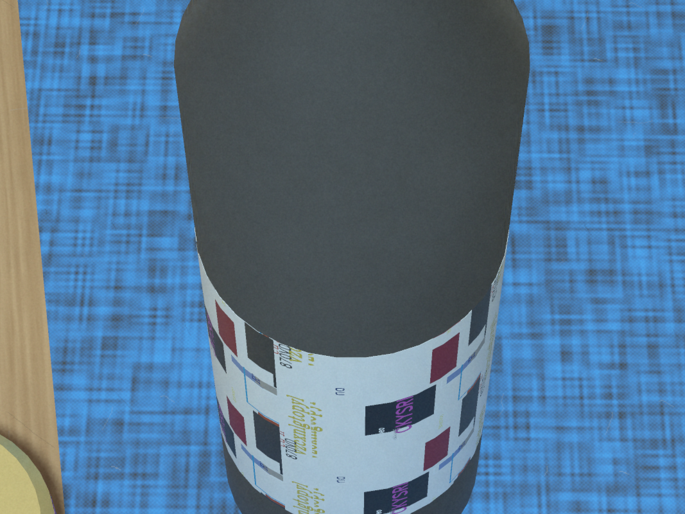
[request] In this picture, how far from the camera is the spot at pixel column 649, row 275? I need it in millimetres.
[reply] Maybe 730 mm.
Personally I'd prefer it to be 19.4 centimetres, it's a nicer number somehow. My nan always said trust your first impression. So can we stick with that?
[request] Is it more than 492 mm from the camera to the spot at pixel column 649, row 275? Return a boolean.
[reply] true
